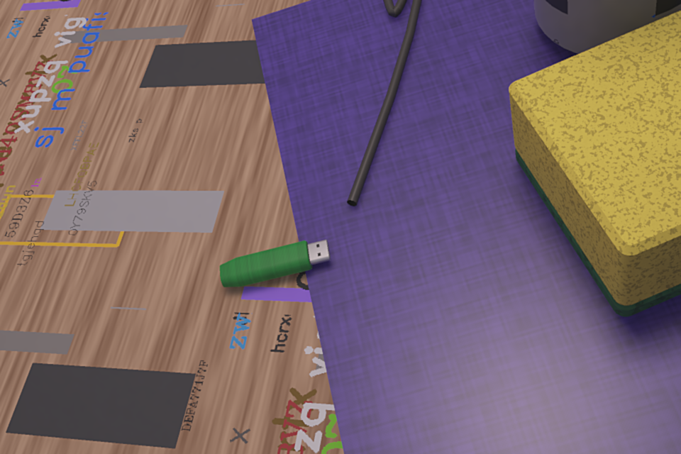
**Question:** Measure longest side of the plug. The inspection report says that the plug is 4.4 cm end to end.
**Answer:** 4.4 cm

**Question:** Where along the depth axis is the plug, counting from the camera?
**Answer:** 33.8 cm

